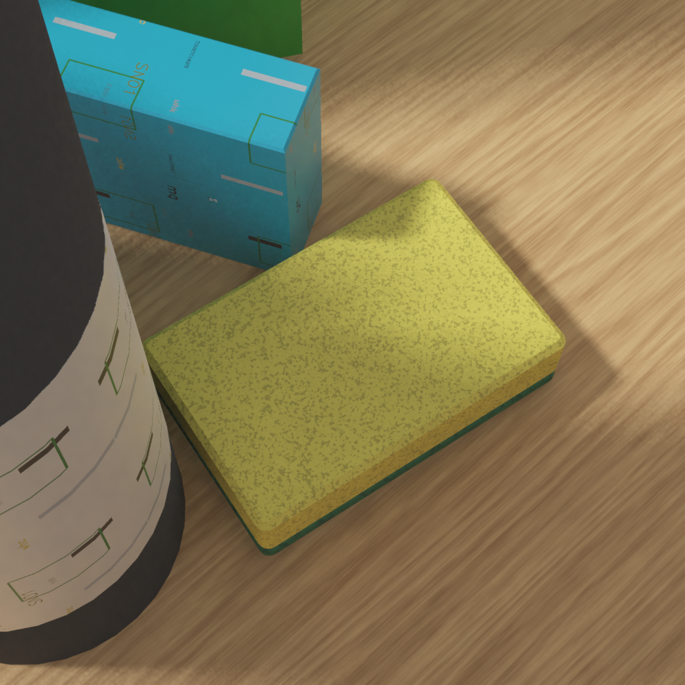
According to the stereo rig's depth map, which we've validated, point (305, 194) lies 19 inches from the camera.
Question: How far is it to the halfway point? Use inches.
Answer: It works out to 9.5 inches.

